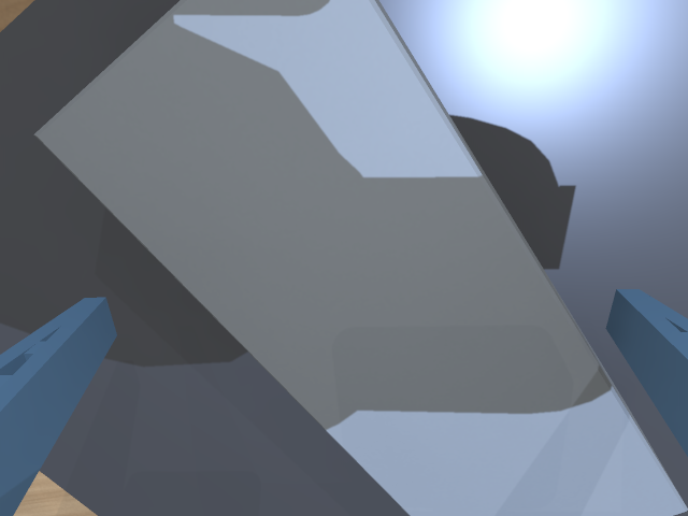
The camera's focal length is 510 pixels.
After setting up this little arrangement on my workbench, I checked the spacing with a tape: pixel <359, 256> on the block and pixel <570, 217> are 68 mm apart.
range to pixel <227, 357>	166 mm.
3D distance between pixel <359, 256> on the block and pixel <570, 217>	68 mm.
